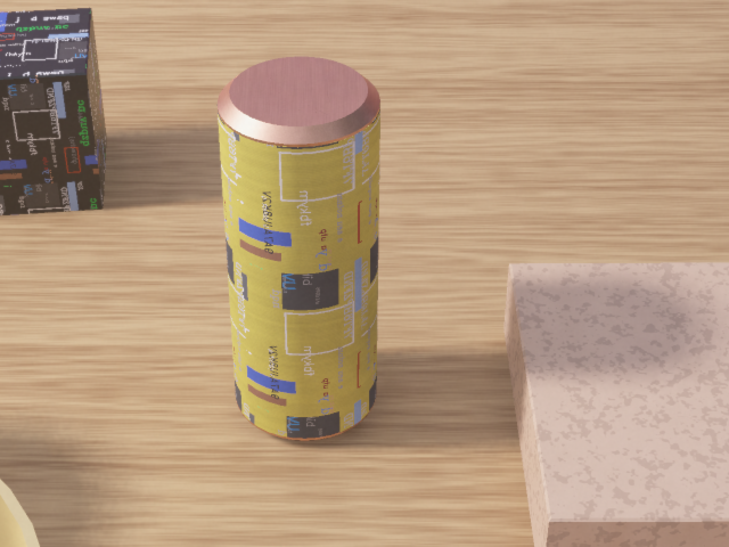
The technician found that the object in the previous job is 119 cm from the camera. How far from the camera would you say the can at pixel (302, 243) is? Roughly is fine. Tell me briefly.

About 48 cm.

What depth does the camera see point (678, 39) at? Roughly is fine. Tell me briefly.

Approximately 79 cm.

